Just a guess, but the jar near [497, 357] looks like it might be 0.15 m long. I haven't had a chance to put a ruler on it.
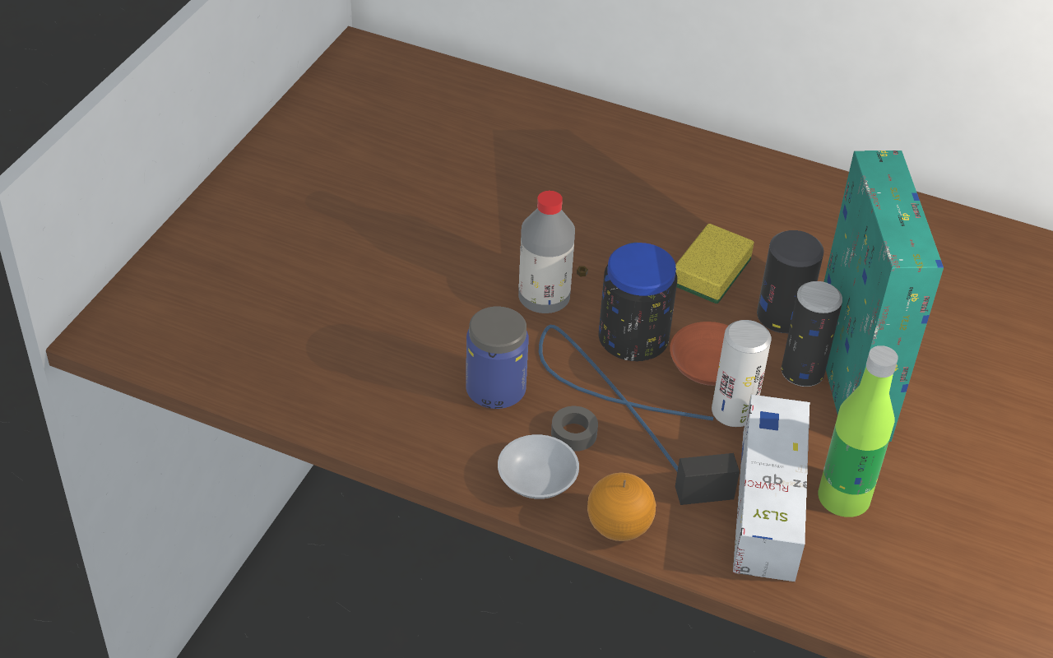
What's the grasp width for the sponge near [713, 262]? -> 0.08 m
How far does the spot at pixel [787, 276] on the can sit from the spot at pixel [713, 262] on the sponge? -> 0.14 m
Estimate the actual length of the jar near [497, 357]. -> 0.12 m
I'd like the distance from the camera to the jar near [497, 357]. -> 1.82 m
